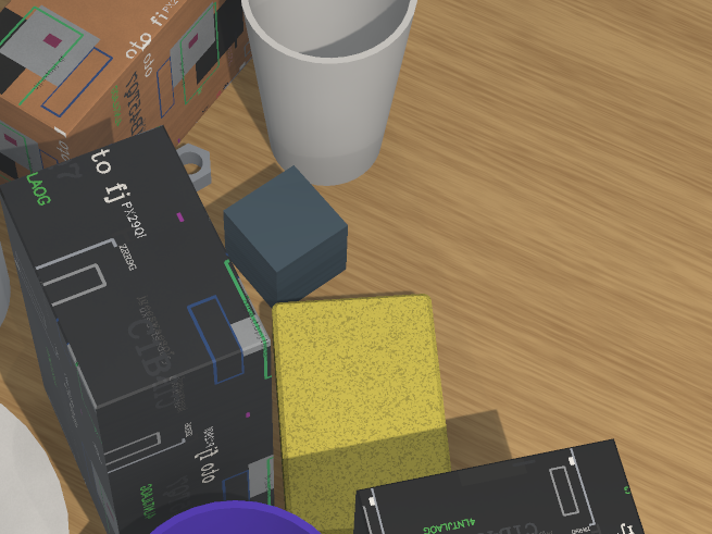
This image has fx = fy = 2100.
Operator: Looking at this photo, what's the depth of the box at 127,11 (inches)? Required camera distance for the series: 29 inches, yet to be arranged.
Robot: 35.5
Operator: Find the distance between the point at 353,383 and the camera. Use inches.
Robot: 35.2
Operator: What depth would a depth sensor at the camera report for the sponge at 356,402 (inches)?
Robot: 35
